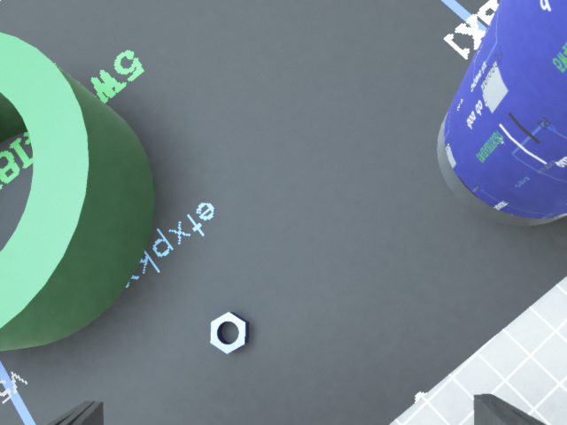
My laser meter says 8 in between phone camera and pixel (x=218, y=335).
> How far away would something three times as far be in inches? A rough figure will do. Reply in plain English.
That comes to 24 in.
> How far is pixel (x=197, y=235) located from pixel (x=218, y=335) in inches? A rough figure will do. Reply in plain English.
Between pixel (x=197, y=235) and pixel (x=218, y=335), the distance is 2 in.
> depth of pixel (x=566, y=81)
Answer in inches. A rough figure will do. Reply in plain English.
The camera is separated from pixel (x=566, y=81) by 4 in.
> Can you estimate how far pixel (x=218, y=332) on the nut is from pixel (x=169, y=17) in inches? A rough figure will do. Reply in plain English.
Going straight from pixel (x=218, y=332) on the nut to pixel (x=169, y=17) covers 7 in.
